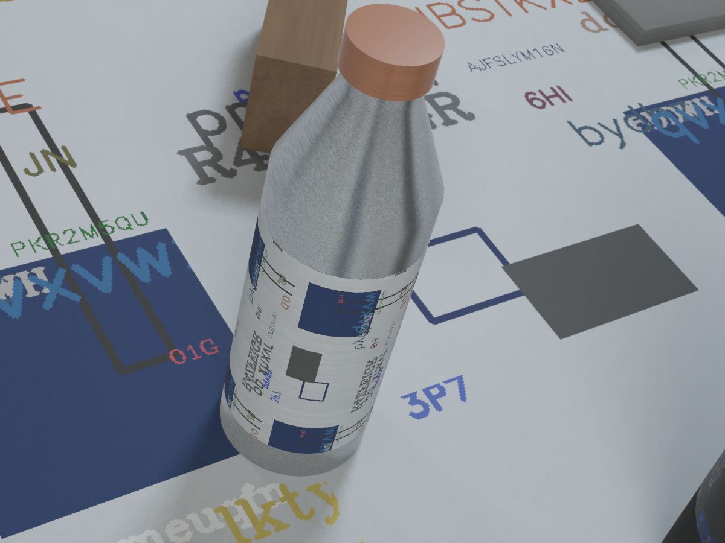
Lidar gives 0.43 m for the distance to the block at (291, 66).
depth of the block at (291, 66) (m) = 0.43
